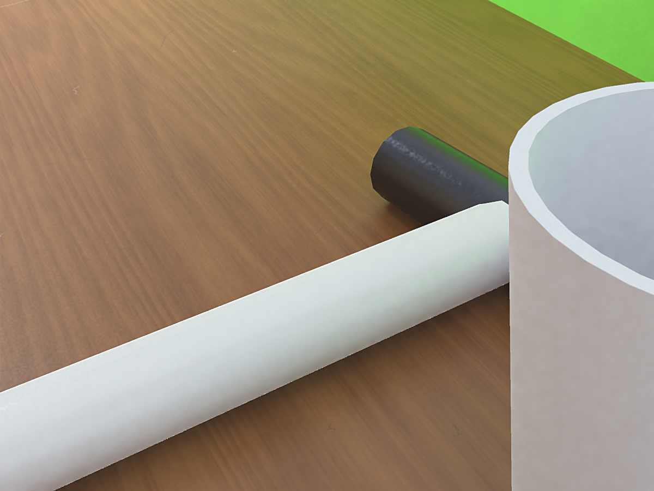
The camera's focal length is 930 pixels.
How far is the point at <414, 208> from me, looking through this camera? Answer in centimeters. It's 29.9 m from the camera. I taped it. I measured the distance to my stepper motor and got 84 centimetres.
That 29.9 m doesn't fit this picture. I'd estimate 29.9 centimetres.
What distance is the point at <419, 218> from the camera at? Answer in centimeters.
30 centimetres
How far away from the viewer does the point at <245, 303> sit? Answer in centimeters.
23.2 centimetres
